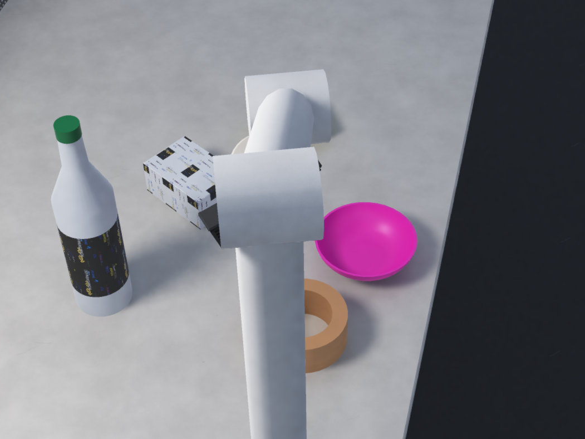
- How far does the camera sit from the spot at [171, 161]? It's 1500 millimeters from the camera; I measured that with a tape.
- 1500 millimeters
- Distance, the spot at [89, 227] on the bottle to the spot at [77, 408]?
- 218 millimeters
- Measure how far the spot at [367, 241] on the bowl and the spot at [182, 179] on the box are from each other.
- 265 millimeters
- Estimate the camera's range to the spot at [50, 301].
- 1399 millimeters
